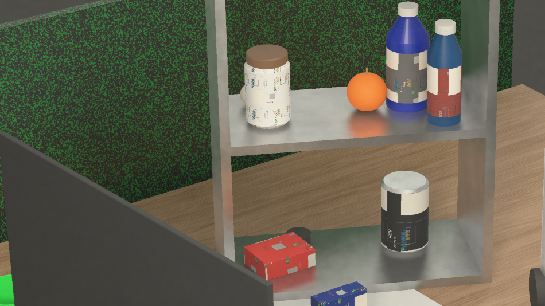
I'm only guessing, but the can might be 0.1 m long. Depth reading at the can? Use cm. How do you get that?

Real size ≈ 12.6 cm
Endpoints: (405, 171), (405, 252)
Size in the image = 252 − 171 = 81 px
Focal length ≈ 1830 px
Depth = focal length × real size / size in the image = 1830 × 12.6 / 81 = 284.7 cm
